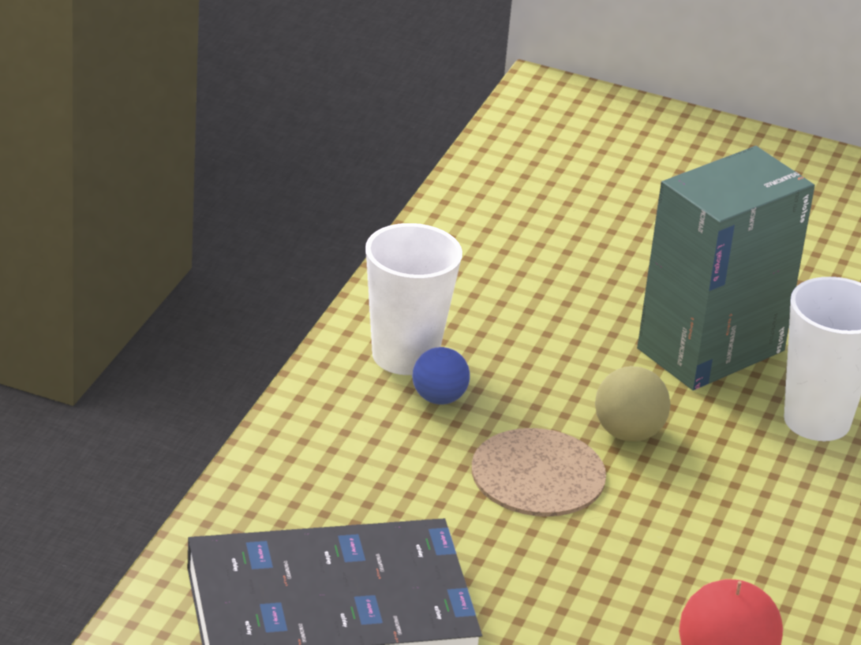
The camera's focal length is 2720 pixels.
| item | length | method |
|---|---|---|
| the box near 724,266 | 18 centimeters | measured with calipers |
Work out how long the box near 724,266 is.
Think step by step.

Real span ≈ 18.0 cm (as stated)
Answer: 18.0 cm
